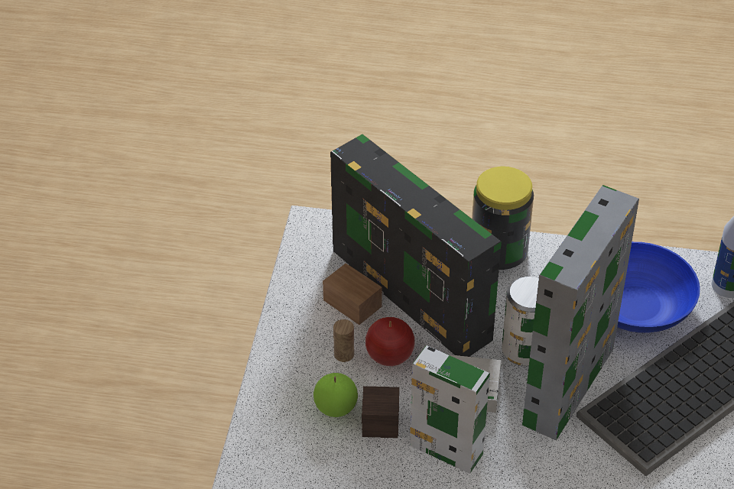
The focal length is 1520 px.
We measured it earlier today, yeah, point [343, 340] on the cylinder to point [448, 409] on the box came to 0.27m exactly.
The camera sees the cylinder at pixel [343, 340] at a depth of 2.46m.
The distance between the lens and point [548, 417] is 2.36m.
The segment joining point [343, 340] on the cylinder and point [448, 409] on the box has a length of 0.27m.
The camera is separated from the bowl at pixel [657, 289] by 2.6m.
